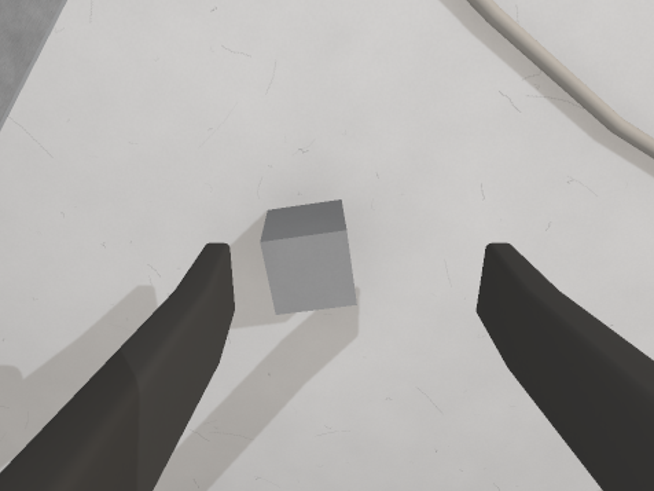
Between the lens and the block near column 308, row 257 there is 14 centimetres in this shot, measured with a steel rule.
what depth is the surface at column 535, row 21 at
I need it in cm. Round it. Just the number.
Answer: 14
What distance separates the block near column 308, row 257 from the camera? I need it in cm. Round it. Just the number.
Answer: 14
